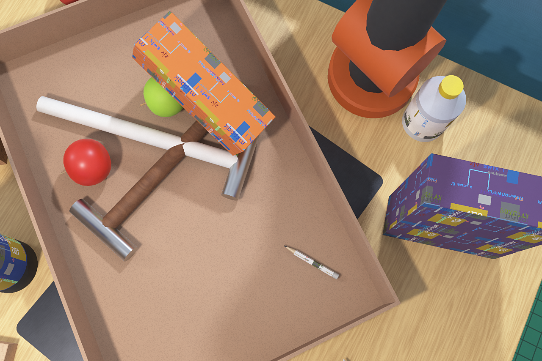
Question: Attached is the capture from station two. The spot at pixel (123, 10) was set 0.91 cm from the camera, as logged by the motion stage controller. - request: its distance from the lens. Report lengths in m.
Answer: That 0.91 cm doesn't fit this picture. I'd estimate 0.909 m.

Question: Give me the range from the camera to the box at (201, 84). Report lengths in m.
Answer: About 0.76 m

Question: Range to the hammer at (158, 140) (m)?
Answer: About 0.844 m

